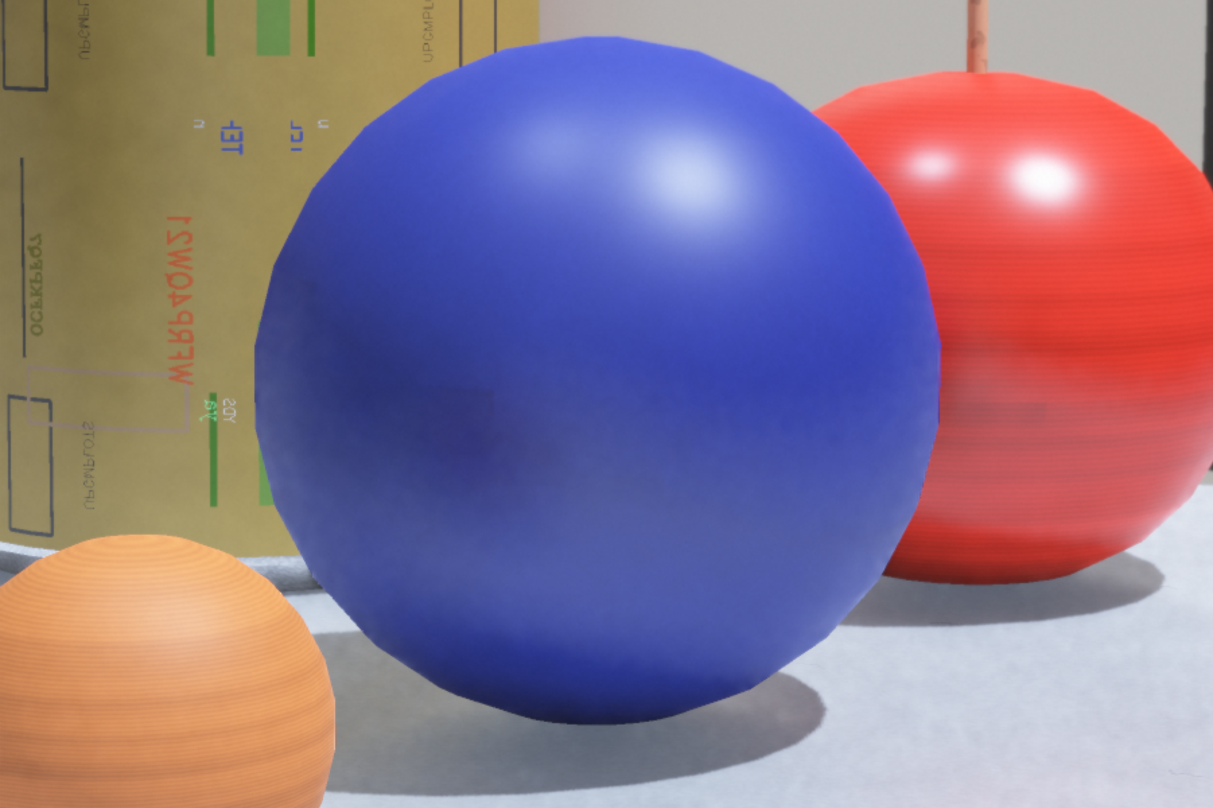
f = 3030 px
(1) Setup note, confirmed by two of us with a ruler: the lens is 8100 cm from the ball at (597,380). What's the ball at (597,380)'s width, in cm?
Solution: Roughly 6.4 cm.
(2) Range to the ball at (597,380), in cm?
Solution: That 8100 cm doesn't fit this picture. I'd estimate 26.3 cm.
